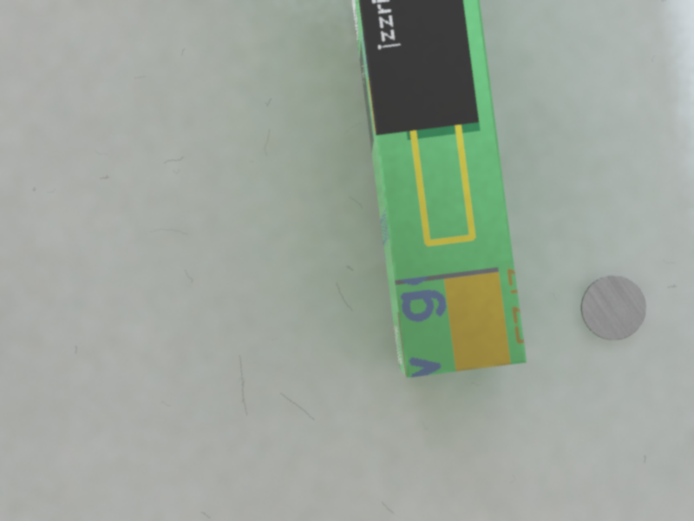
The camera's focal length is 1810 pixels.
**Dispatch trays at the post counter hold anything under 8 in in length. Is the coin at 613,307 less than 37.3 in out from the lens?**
yep

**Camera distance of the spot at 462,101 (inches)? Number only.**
21.8

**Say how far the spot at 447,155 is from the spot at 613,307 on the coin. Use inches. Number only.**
4.4

